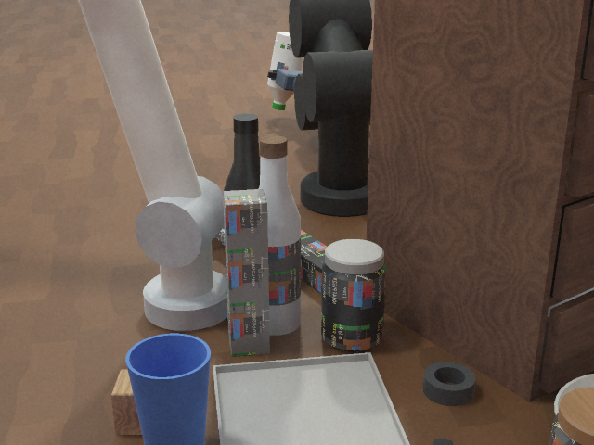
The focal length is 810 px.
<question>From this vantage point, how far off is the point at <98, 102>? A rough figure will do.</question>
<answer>193 cm.</answer>
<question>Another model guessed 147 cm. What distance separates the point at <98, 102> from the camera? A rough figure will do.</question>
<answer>193 cm.</answer>
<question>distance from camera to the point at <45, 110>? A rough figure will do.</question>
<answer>186 cm.</answer>
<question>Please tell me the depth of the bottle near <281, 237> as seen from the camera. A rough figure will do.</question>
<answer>90 cm.</answer>
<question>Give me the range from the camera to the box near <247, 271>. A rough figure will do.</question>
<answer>87 cm.</answer>
